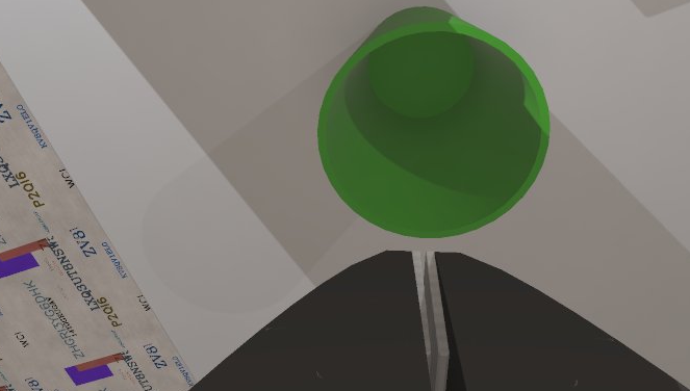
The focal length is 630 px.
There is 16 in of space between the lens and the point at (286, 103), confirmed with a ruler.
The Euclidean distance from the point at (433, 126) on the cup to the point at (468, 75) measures 1.5 in.
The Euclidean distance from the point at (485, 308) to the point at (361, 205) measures 7.3 in.
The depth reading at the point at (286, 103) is 16 in.
